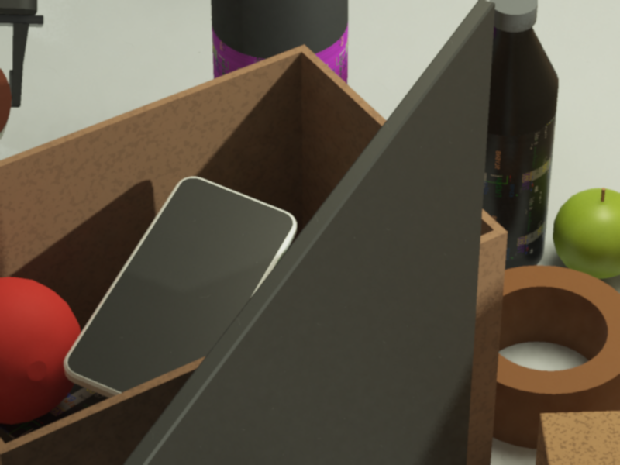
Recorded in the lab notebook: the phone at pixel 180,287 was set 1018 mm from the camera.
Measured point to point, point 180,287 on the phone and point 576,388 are 212 mm apart.
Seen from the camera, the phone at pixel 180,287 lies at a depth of 1018 mm.
